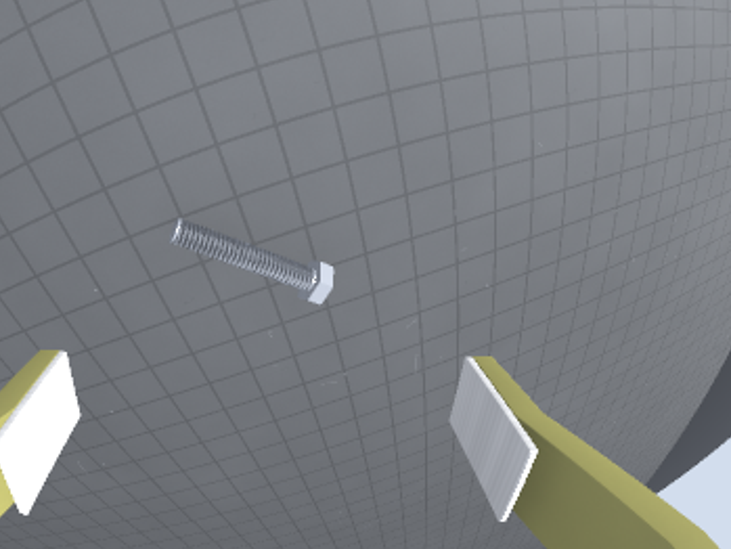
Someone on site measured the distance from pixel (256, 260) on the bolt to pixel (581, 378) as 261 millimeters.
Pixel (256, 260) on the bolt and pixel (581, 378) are 261 millimeters apart.
